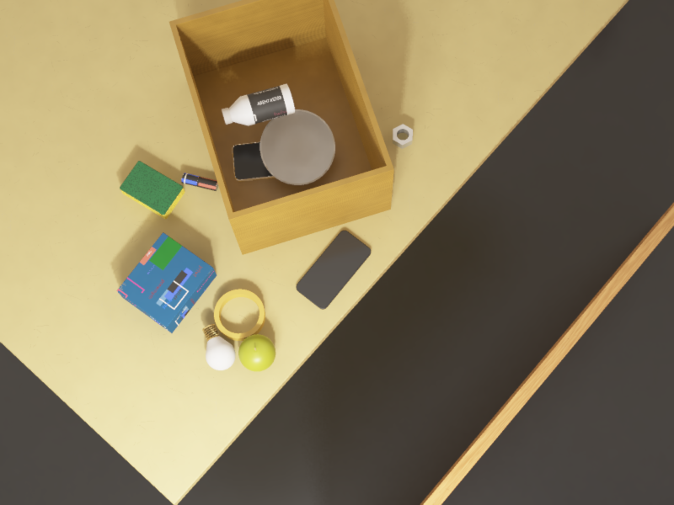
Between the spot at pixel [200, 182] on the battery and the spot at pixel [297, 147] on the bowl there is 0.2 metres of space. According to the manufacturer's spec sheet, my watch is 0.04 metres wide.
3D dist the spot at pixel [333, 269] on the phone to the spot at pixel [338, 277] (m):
0.02
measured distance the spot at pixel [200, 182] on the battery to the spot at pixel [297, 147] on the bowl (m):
0.2
